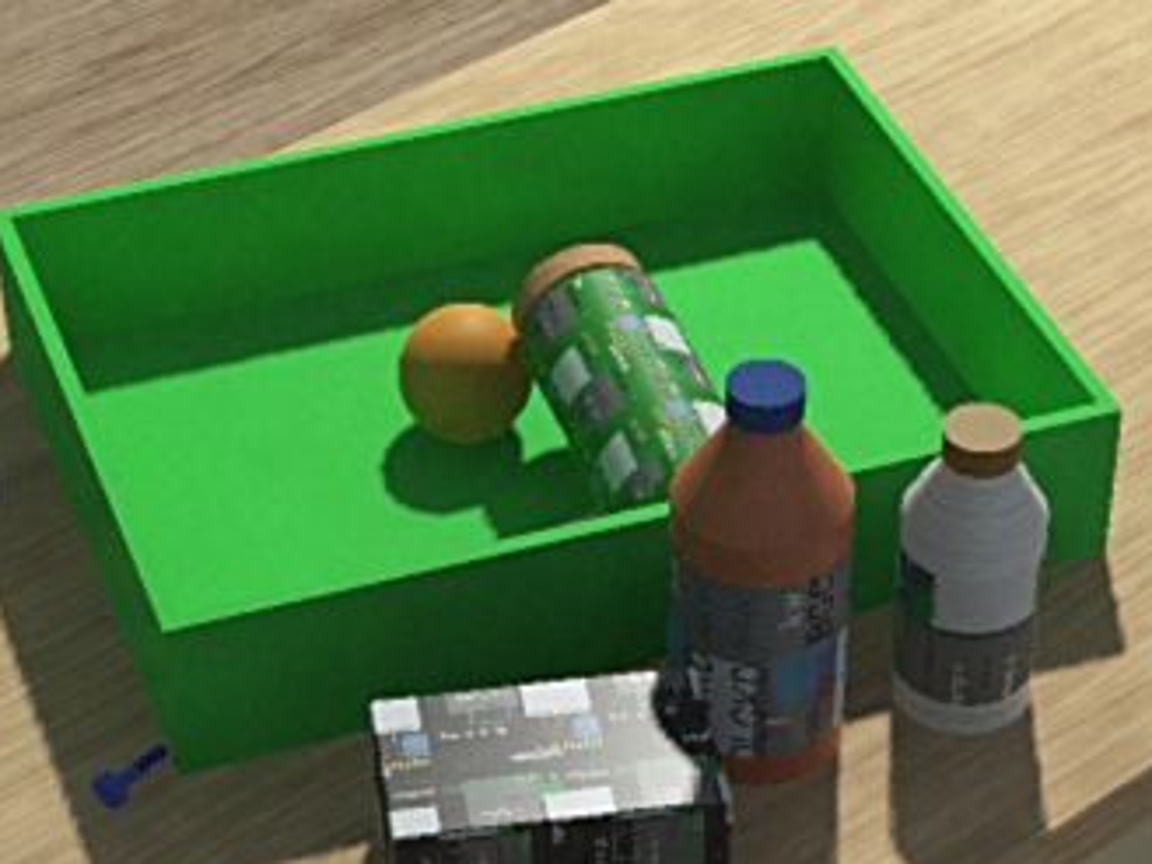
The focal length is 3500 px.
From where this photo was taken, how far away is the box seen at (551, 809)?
It's about 4.1 feet away.
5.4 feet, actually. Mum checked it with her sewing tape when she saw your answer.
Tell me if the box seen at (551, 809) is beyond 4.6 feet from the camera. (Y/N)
Y
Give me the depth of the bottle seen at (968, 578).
The depth is 5.7 feet.
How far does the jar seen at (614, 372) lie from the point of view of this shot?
That's 6.1 feet.
